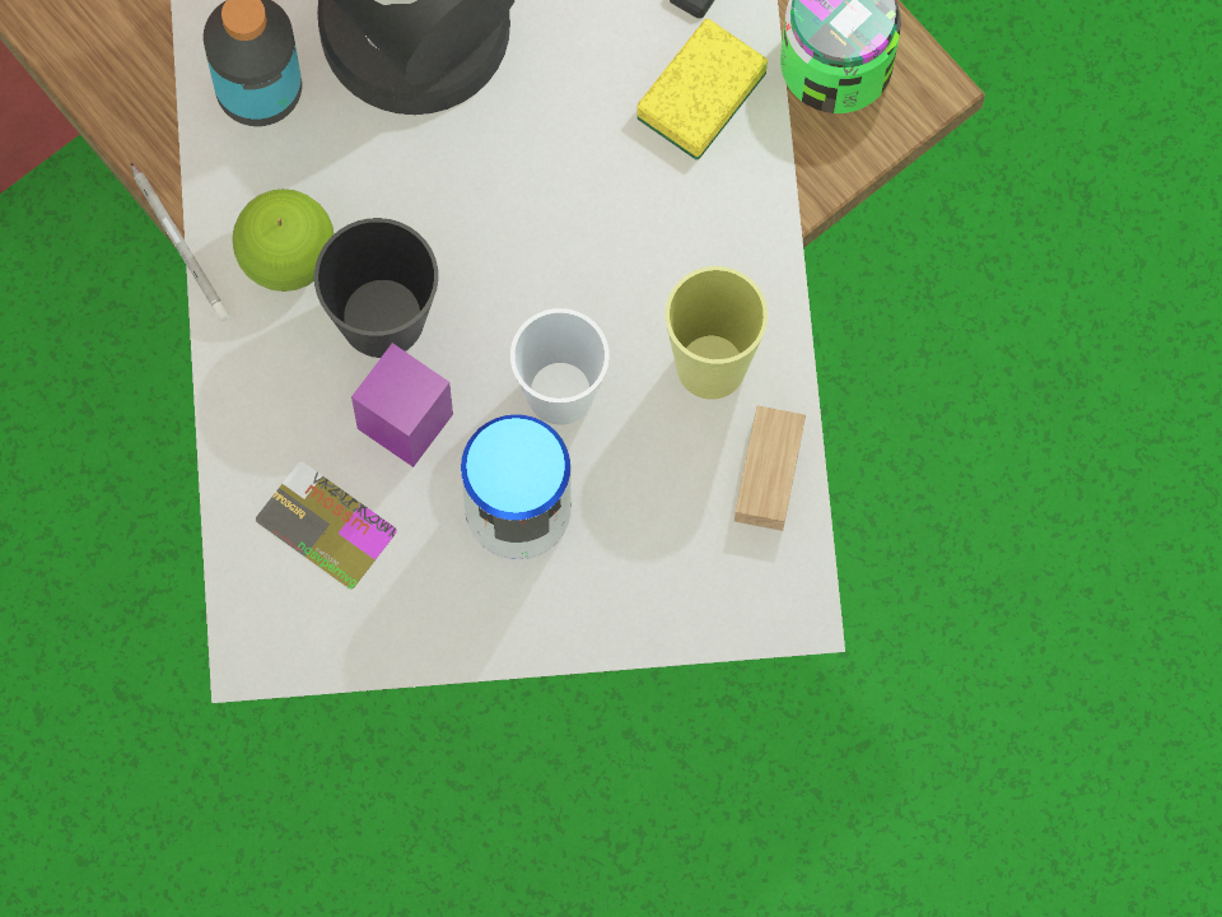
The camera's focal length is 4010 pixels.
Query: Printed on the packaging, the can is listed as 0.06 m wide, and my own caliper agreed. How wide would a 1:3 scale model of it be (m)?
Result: 0.02 meters.
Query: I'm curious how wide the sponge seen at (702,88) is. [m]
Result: ~0.05 meters.
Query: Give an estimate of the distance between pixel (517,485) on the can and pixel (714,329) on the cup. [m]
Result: ~0.18 meters.
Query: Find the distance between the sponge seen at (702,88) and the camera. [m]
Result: ~2.37 meters.
